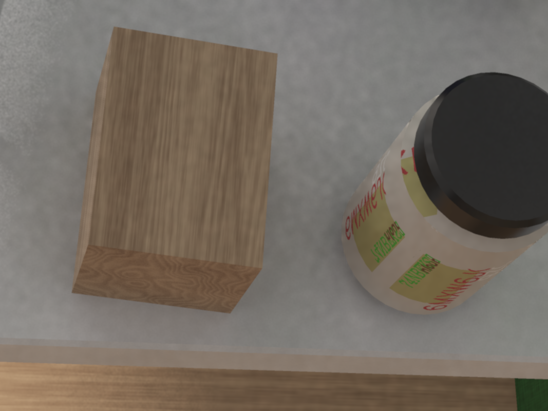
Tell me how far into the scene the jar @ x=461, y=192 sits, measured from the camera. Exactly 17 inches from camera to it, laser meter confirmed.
17 inches
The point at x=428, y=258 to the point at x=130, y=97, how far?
4.2 inches
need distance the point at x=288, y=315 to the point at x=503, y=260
3.3 inches
